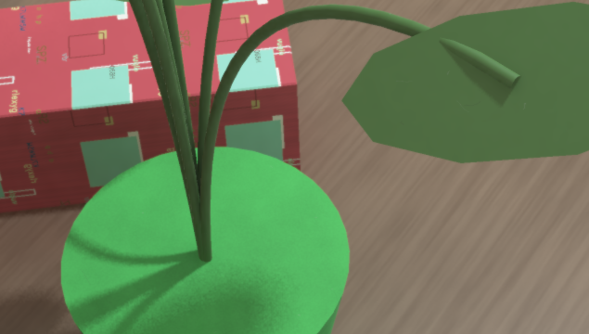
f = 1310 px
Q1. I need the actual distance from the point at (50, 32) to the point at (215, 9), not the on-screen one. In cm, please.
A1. ~25.4 cm

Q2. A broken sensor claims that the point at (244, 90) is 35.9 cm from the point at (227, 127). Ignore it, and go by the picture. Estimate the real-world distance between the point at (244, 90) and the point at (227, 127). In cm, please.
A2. ~2.7 cm

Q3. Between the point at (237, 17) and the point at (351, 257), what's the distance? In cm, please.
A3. ~13.4 cm

